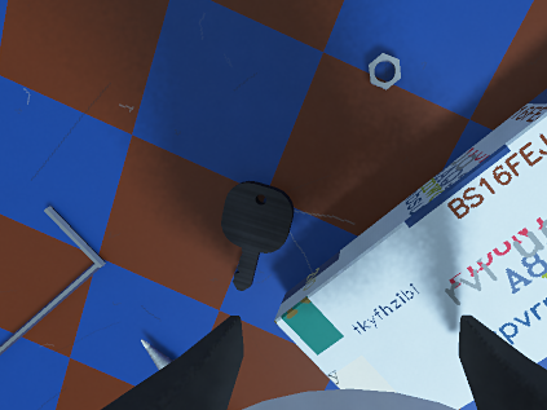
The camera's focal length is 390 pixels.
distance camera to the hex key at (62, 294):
6.8 inches
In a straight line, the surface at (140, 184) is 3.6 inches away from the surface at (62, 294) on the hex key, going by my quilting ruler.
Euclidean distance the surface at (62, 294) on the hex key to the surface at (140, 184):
3.6 inches
